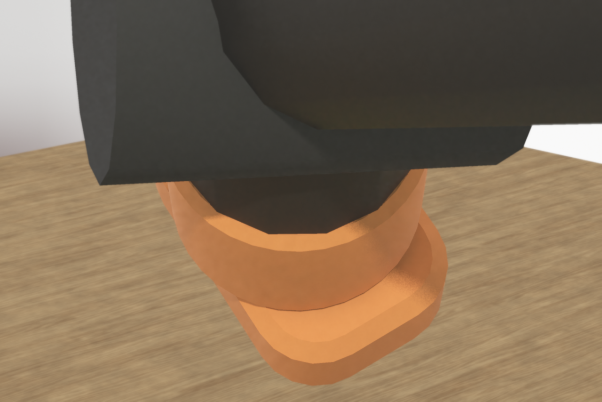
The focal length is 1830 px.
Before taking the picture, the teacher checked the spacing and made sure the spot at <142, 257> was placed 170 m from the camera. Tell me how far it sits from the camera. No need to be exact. It looks closer to 166 in, so I'd double-check that 170 m.
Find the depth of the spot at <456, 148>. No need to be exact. About 16 in.
